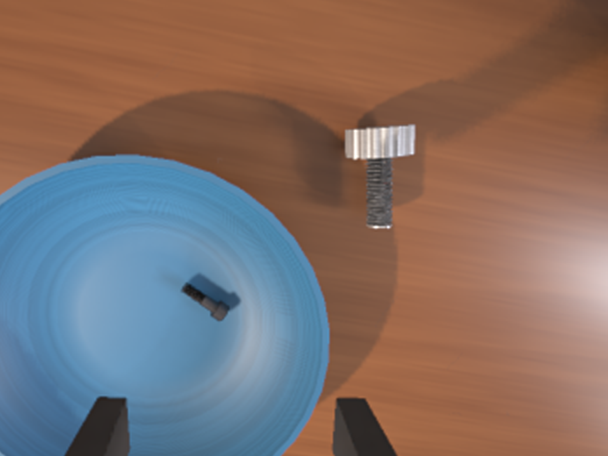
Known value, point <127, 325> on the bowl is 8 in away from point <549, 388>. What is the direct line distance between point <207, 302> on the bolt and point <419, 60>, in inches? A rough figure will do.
5 in
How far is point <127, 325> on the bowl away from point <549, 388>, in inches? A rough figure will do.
8 in
